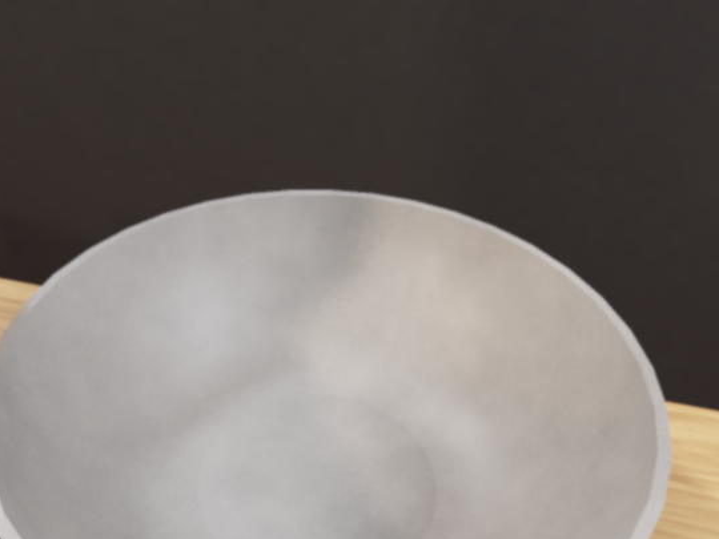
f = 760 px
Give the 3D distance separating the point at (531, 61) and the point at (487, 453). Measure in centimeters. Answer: 38.6
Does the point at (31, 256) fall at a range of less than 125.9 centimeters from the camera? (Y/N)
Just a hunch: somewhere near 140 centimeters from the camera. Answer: Y.
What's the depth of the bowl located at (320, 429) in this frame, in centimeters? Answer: 24.3
